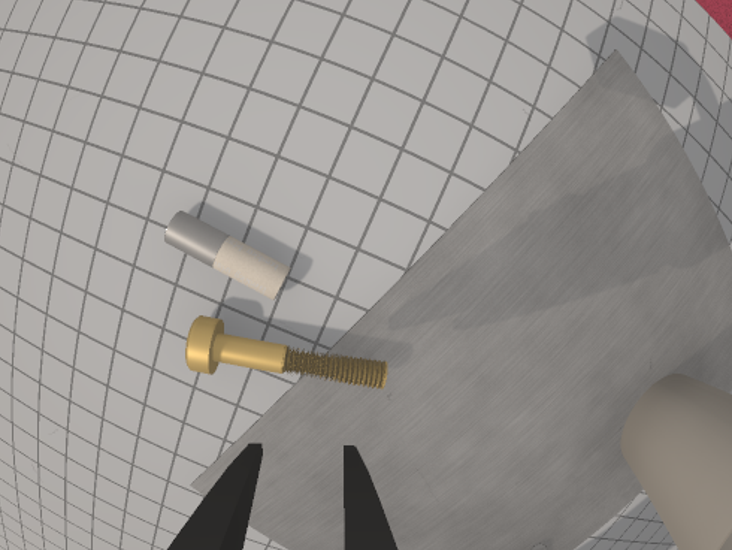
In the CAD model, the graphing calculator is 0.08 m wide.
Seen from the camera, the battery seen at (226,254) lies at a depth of 0.145 m.
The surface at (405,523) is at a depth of 0.193 m.
